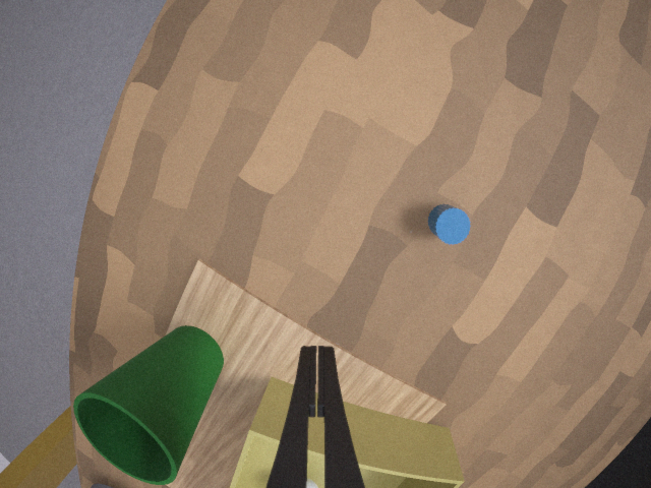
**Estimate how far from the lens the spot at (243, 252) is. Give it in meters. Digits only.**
0.196

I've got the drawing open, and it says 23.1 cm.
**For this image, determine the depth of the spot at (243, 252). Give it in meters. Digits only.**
0.231

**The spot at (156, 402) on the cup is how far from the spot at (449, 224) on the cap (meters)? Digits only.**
0.203

